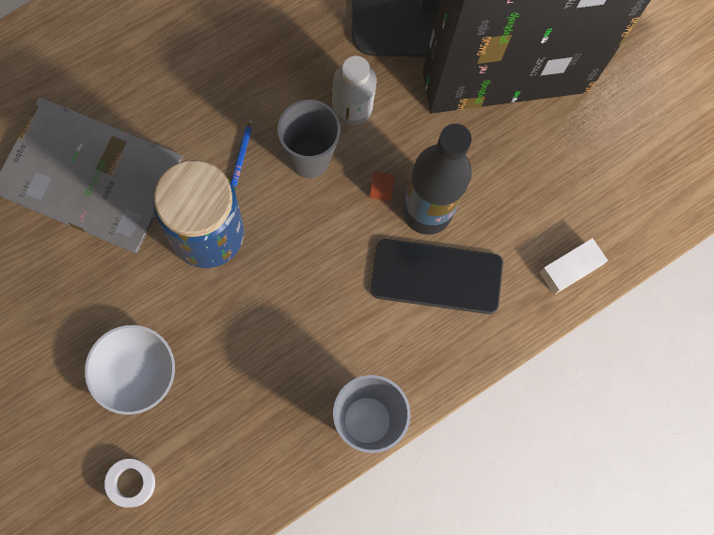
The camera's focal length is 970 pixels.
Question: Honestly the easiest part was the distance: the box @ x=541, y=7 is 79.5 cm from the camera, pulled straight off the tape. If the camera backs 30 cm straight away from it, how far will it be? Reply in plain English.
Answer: It works out to 109.5 cm.

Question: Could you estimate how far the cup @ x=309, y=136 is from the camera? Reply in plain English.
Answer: The depth of the cup @ x=309, y=136 is 95.7 cm.

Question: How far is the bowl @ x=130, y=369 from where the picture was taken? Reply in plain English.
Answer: The distance from the camera to the bowl @ x=130, y=369 is 90.5 cm.

